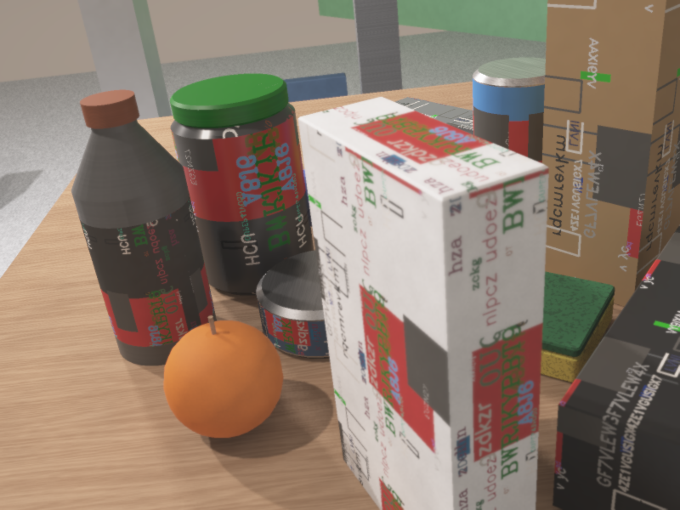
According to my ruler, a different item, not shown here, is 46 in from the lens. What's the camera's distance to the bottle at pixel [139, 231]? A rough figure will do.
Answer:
16 in
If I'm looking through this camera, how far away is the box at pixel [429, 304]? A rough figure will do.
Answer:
9 in
